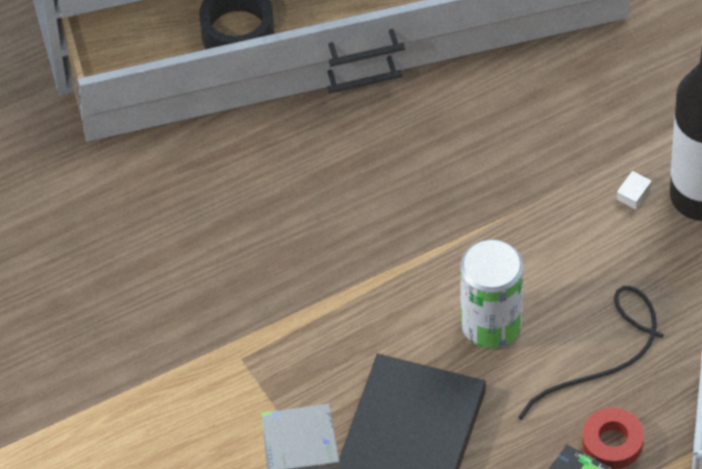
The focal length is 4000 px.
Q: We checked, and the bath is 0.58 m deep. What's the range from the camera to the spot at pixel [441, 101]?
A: Around 5.48 m
